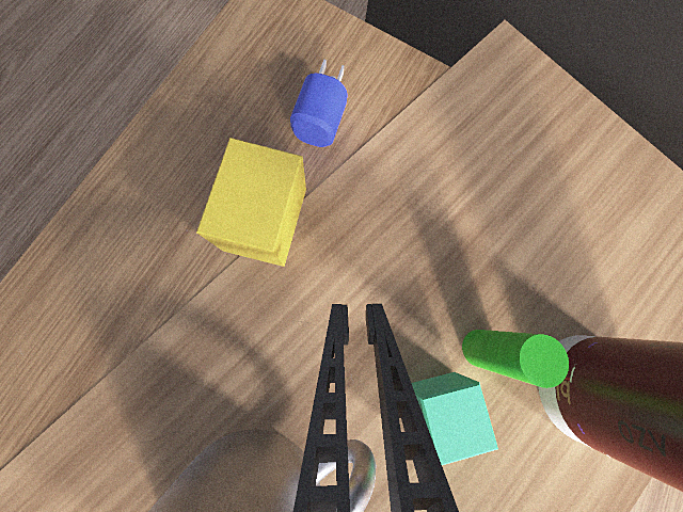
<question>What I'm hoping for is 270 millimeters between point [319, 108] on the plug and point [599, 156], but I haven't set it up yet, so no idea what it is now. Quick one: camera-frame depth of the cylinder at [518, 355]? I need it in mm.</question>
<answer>145 millimeters</answer>
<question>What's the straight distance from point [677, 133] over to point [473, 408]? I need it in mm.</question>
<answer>599 millimeters</answer>
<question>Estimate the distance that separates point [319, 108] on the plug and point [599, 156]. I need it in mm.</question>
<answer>213 millimeters</answer>
